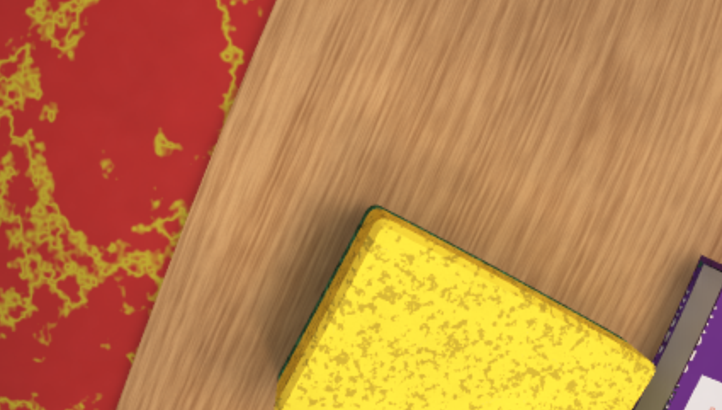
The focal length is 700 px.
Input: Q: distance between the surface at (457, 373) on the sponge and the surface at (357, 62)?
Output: 96mm
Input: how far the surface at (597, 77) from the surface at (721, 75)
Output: 48mm
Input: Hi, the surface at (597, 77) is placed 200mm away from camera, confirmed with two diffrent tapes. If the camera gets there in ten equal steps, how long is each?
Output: 20mm
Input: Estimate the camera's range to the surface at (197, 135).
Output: 196mm
